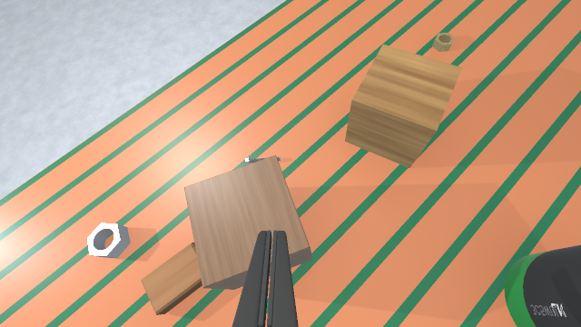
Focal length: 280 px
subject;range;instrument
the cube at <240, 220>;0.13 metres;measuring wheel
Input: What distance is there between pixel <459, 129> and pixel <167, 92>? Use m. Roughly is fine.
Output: 0.23 metres
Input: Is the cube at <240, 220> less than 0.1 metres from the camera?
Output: No.
